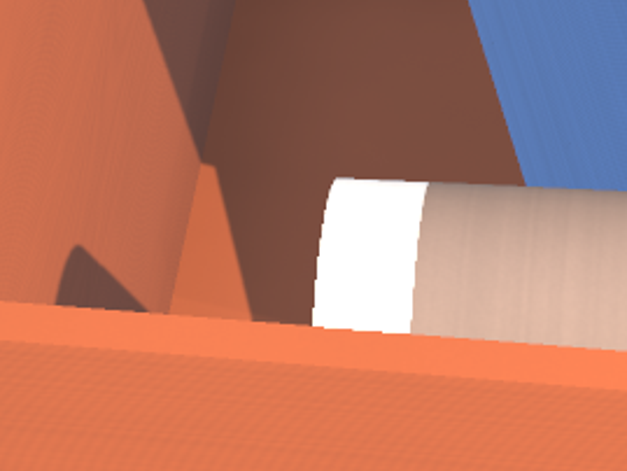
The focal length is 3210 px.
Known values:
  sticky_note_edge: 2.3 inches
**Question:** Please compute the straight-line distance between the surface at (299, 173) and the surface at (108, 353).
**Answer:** 14.3 inches

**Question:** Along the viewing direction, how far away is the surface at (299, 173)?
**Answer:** 31.8 inches

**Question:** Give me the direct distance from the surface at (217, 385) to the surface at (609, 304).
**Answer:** 2.8 inches

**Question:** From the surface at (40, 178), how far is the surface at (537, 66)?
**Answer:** 5.4 inches

